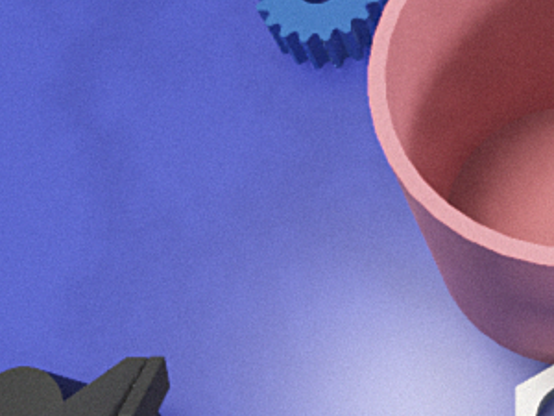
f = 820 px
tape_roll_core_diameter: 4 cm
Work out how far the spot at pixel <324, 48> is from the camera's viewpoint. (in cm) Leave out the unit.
24.1

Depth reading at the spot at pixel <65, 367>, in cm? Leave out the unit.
23.7

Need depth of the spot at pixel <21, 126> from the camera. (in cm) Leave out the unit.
27.3

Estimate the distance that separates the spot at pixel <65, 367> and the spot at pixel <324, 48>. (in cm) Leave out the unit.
11.4

